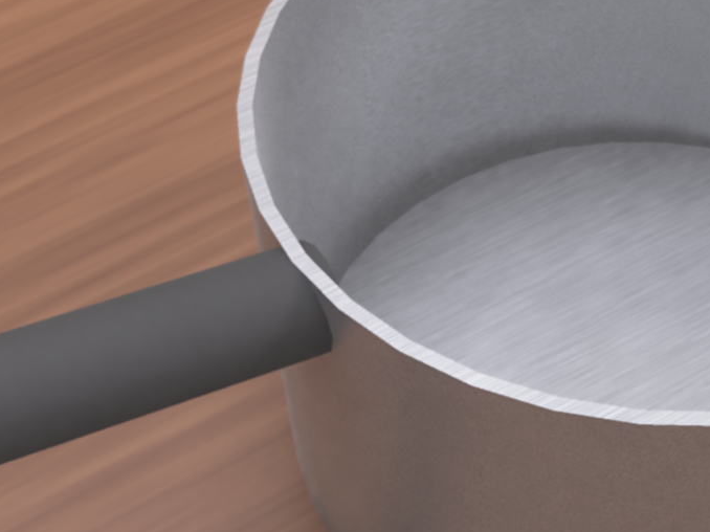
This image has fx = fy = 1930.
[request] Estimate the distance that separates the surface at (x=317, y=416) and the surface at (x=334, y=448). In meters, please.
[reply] 0.008
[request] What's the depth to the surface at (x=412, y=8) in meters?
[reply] 0.445
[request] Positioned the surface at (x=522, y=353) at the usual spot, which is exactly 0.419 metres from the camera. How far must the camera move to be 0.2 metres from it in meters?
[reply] 0.219
